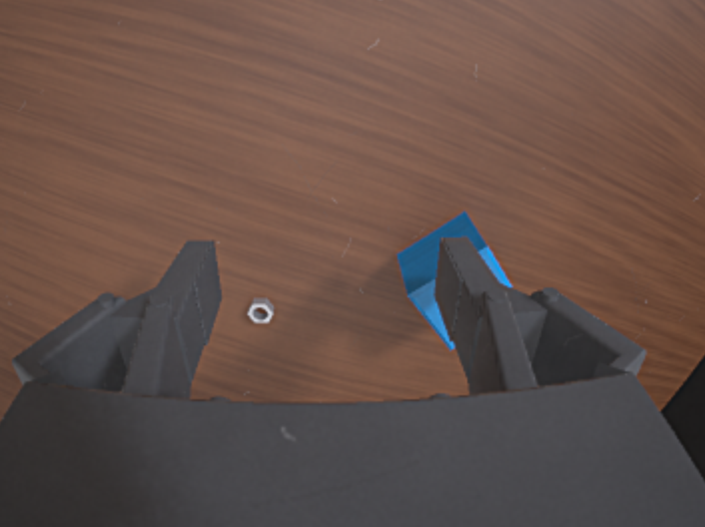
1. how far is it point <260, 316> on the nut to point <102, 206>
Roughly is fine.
8 cm.
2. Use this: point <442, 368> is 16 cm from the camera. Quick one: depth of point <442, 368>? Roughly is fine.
16 cm.
